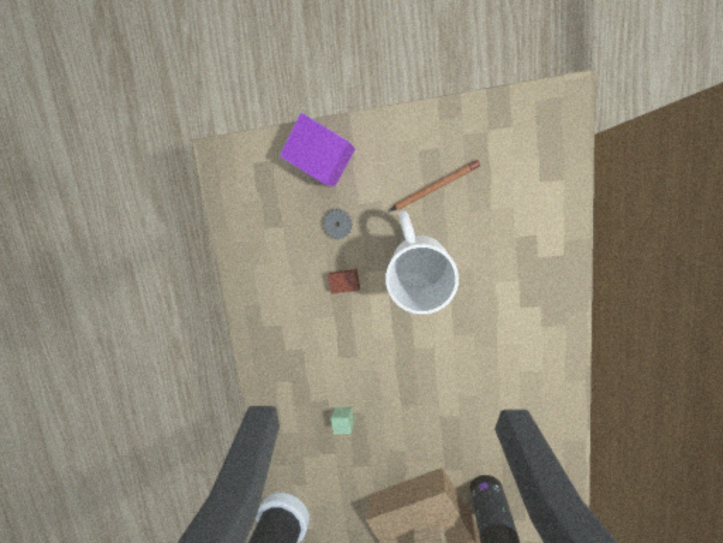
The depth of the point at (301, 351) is 495 mm.
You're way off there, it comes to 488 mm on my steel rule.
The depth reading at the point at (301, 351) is 488 mm.
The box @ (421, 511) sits 456 mm from the camera.
